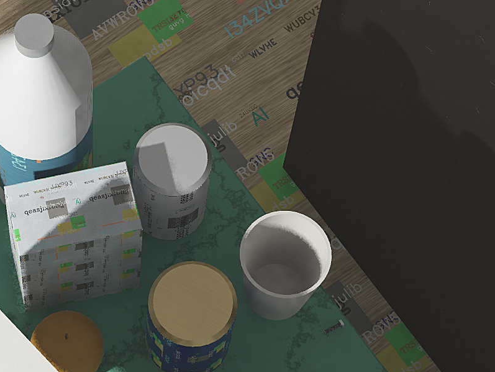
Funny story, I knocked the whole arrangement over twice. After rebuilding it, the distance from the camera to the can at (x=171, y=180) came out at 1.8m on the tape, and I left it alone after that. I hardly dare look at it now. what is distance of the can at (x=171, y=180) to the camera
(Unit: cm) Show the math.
Depth ≈ 180.0 cm (as stated)
No estimate is needed, so the answer is 180.0 cm.
